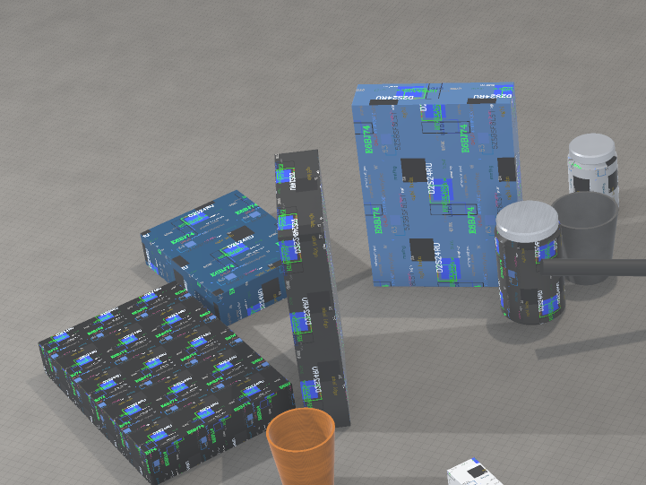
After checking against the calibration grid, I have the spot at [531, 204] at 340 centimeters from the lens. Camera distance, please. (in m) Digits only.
3.4

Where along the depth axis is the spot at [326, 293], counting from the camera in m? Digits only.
3.12

